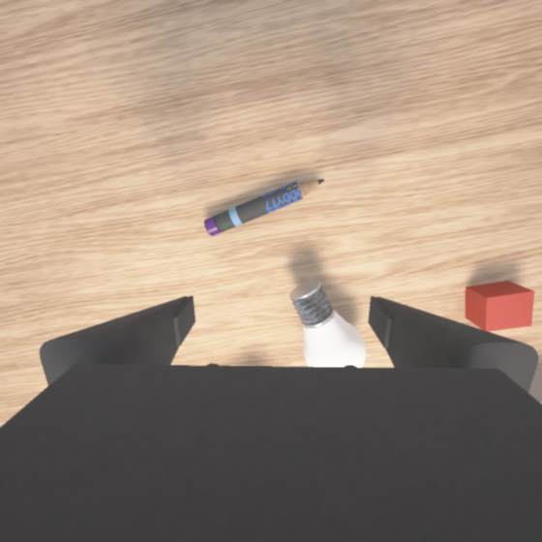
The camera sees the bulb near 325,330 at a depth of 19 cm.
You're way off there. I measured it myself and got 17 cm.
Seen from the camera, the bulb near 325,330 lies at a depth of 17 cm.
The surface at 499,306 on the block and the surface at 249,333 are 17 cm apart.
